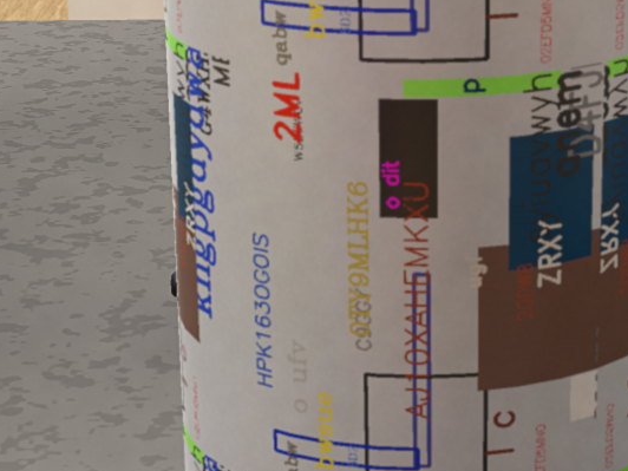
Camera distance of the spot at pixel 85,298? 16.3 inches
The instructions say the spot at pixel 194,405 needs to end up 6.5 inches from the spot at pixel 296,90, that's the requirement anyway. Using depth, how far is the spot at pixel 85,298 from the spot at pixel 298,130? 6.6 inches
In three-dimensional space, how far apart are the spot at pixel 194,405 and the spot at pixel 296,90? 2 inches
